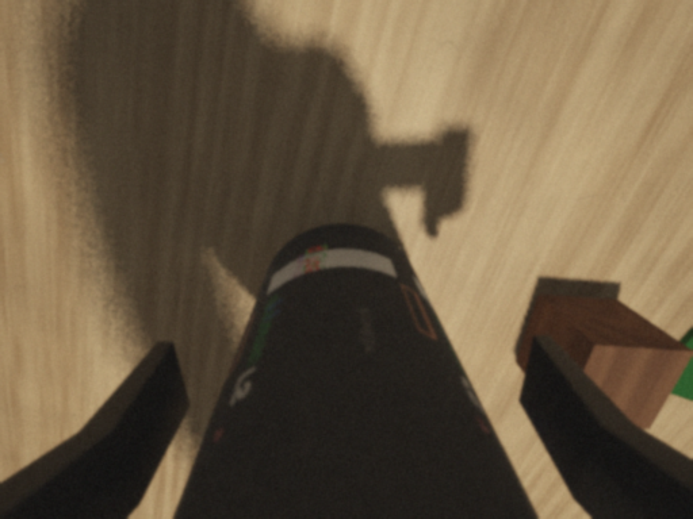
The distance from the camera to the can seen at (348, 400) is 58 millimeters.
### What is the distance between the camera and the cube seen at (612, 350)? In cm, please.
Depth: 13.2 cm.

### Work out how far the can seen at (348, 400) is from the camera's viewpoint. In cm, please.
The depth is 5.8 cm.

